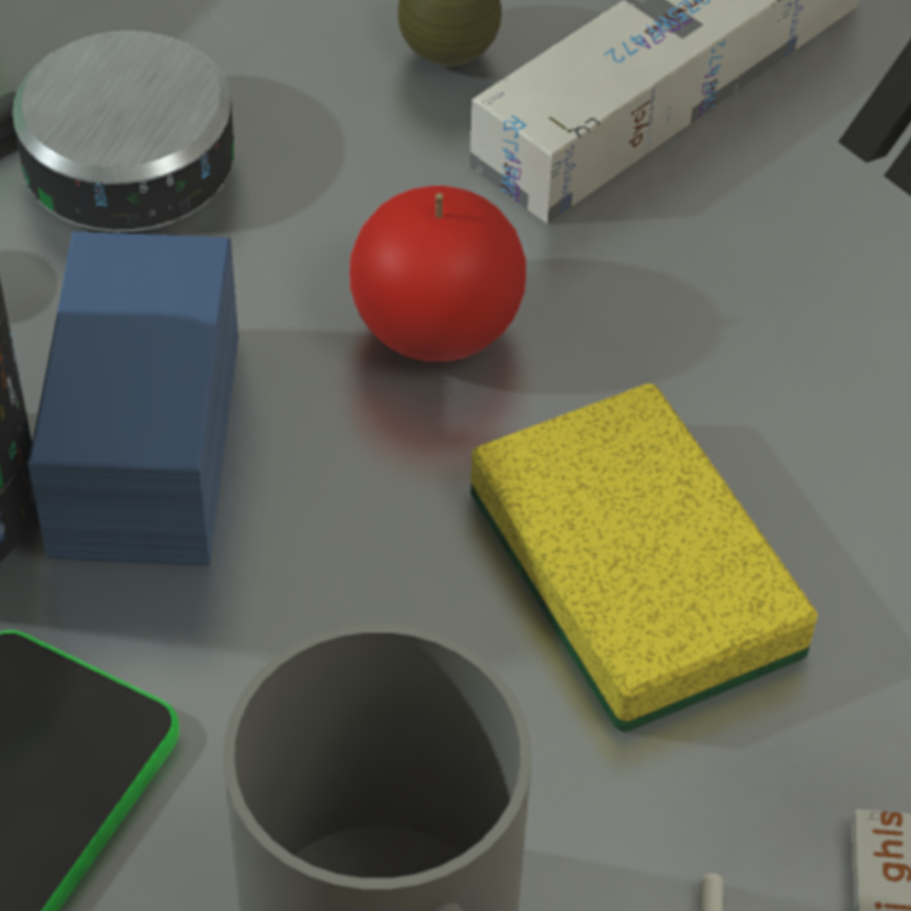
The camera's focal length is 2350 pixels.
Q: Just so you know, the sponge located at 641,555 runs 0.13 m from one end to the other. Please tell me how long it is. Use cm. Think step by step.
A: True size = 13.0 cm (as stated)
No estimate is needed, so the answer is 13.0 cm.
